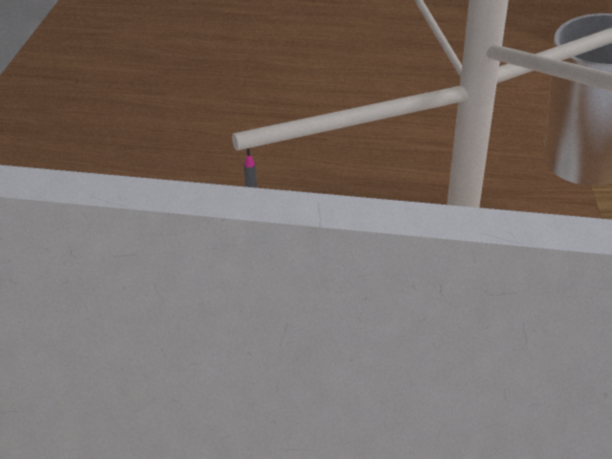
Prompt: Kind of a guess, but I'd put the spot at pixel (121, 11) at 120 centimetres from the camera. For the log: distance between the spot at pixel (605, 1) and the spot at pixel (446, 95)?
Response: 58.8 centimetres

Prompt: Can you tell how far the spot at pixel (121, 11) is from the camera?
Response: 109.2 centimetres

